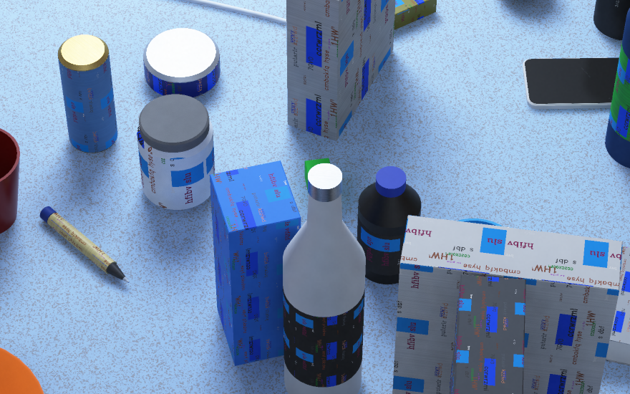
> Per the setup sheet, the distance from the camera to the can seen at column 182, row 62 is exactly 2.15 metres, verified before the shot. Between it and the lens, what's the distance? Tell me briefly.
Depth: 2.15 metres.
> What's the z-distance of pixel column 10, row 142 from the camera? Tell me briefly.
That's 2 metres.
